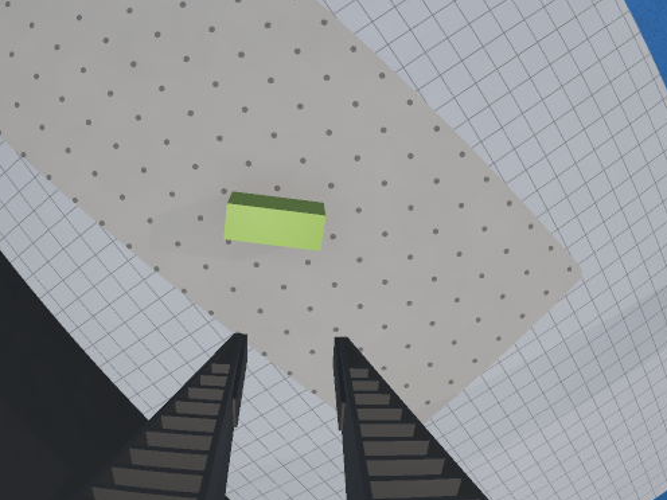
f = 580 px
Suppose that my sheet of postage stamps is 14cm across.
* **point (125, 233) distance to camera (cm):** 49.7
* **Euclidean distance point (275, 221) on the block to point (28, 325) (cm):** 61.6
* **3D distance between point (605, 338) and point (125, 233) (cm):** 49.8
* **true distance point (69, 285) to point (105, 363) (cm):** 9
